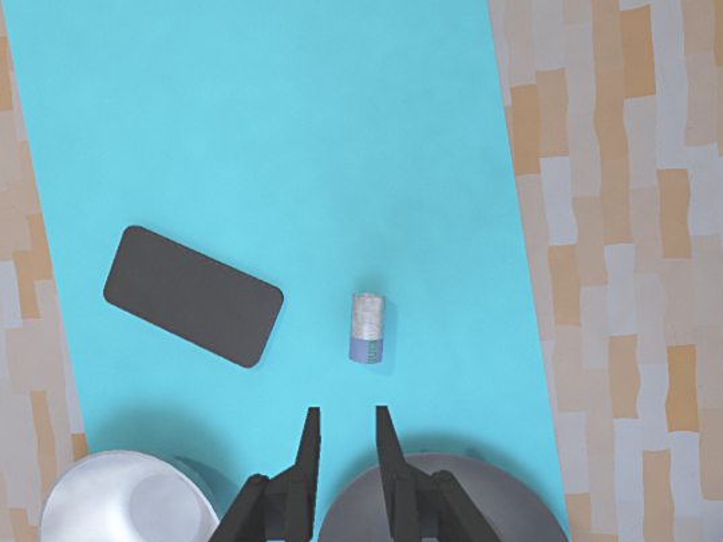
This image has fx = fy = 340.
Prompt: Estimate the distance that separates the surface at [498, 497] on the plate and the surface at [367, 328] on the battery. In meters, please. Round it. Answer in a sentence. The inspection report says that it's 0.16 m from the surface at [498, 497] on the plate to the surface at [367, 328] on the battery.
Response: The Euclidean distance from the surface at [498, 497] on the plate to the surface at [367, 328] on the battery measures 0.16 m.

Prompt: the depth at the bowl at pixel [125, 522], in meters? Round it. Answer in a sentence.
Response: The scene depth at the bowl at pixel [125, 522] is 0.29 m.

